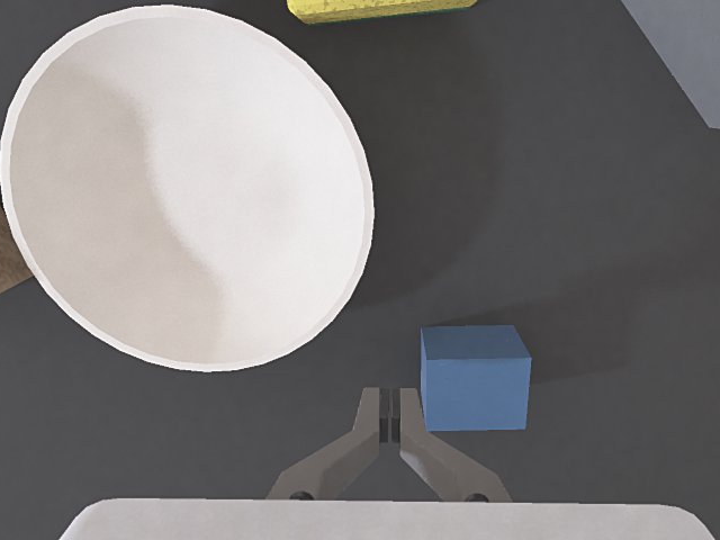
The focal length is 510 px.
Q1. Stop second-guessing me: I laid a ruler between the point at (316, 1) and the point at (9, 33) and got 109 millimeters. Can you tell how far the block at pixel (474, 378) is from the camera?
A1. It's 180 millimeters away.

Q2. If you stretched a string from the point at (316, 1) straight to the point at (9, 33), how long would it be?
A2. It comes to 109 millimeters.

